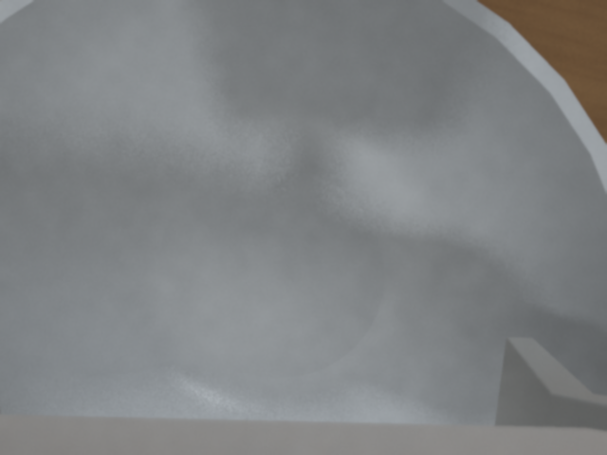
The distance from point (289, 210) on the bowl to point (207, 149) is 0.028 metres.
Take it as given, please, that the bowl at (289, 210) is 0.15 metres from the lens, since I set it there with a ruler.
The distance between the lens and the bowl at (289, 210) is 0.15 metres.
